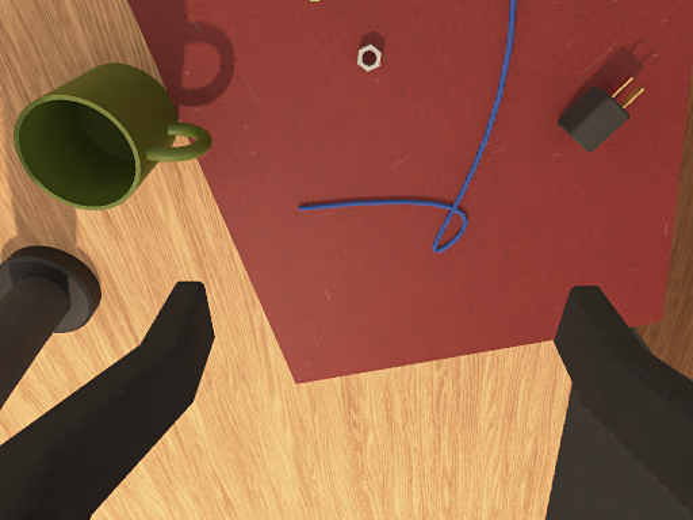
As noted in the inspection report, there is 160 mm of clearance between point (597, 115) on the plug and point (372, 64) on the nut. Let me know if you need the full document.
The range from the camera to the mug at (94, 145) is 390 mm.
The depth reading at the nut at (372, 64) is 356 mm.
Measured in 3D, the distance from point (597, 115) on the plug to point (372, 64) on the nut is 160 mm.
